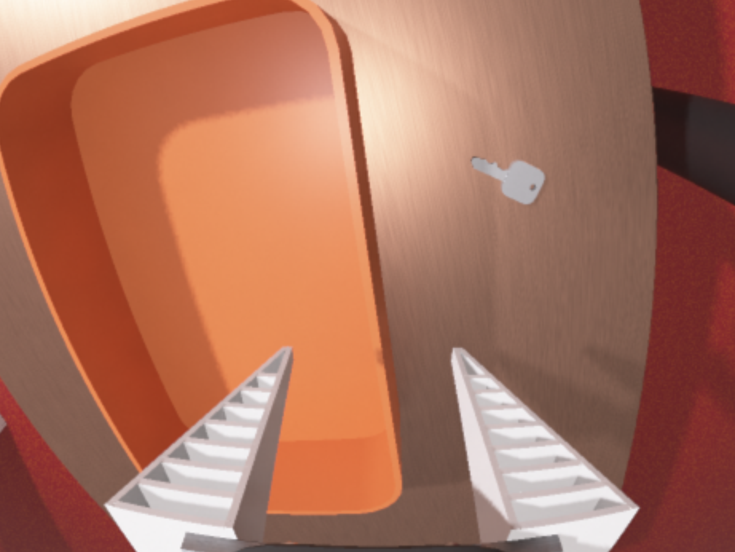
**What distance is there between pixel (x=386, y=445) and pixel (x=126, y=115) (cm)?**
28.9 centimetres

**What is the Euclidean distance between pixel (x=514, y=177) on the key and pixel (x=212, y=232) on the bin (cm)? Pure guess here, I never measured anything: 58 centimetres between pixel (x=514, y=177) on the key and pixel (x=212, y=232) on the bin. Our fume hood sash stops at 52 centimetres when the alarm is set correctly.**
18.4 centimetres

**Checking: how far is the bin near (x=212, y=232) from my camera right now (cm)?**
26.9 centimetres

